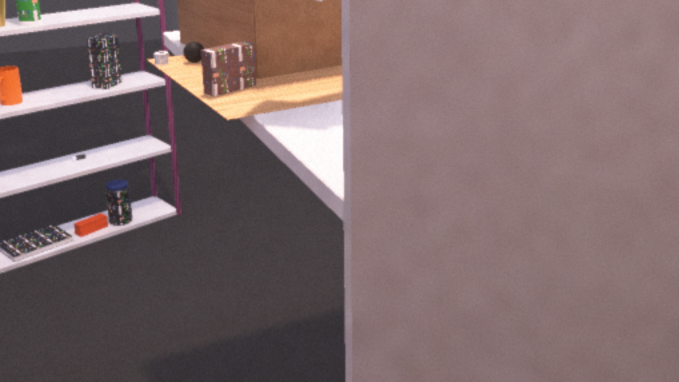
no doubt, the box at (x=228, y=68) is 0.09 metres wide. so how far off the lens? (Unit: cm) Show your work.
Actual size ≈ 9.0 cm (your figure)
Edges: (202, 70), (254, 66)
Size in pixels = √((254 - 202)² + (70 - 66)²) = 52 px
Focal length ≈ 770 px
Depth = focal length × actual size / size in pixels = 770 × 9.0 / 52 = 133.3 cm
